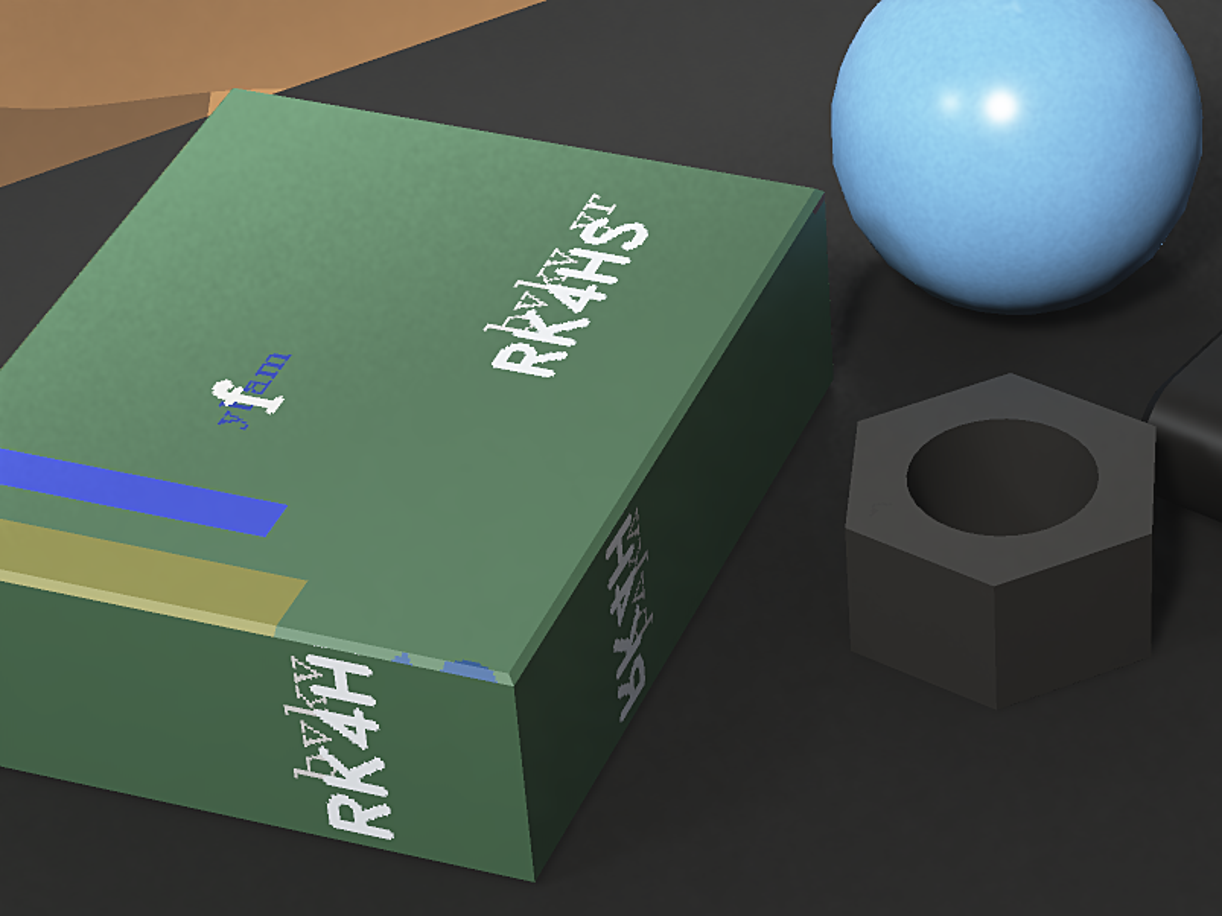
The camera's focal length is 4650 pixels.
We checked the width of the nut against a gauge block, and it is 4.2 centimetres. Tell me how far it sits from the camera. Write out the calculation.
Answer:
Actual size ≈ 4.2 cm (given)
Edges: (846, 539), (1154, 543)
Apparent size = sqrt((1154 - 846)^2 + (543 - 539)^2) = 308 px
Depth = focal length * actual size / apparent size = 4650 * 4.2 / 308 = 63.4 cm
